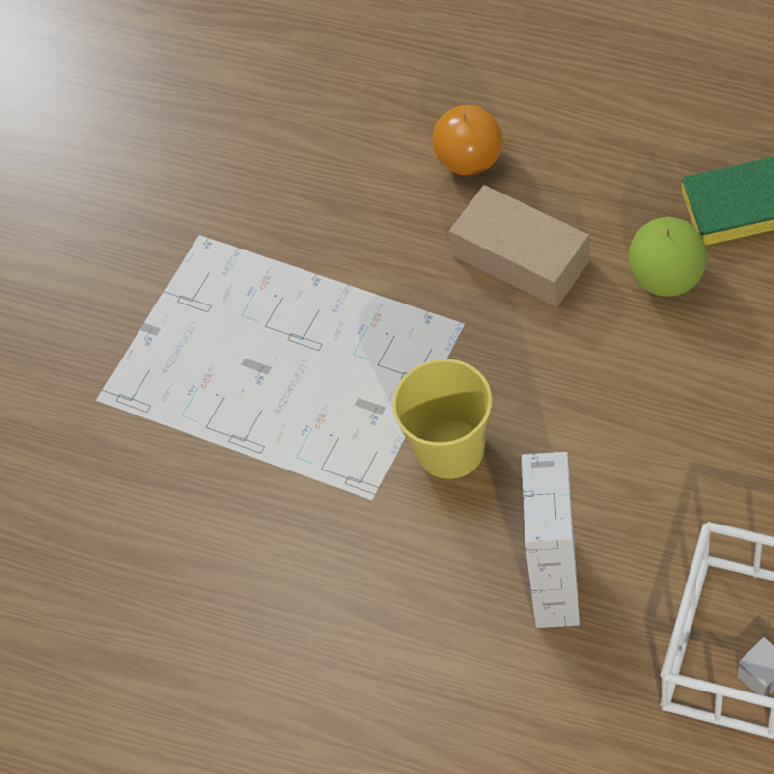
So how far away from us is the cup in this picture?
approx. 1.82m
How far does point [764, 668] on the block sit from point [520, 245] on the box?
approx. 0.49m
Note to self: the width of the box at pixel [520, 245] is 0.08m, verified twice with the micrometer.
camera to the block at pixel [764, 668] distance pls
approx. 1.73m
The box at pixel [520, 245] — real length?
approx. 0.14m
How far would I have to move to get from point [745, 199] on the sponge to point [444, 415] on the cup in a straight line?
approx. 0.39m
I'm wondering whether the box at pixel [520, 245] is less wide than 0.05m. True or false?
false
